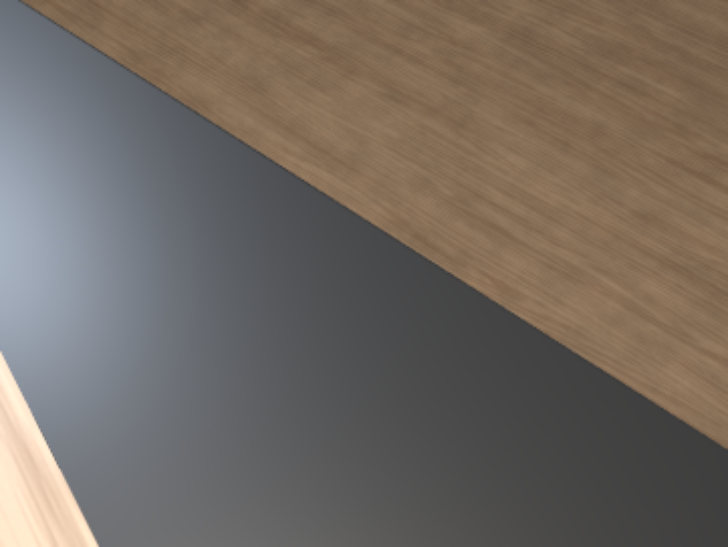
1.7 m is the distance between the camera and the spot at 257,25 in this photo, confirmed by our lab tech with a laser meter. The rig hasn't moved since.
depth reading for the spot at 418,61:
1.64 m
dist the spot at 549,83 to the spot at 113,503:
1.488 m
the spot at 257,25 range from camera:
1.7 m
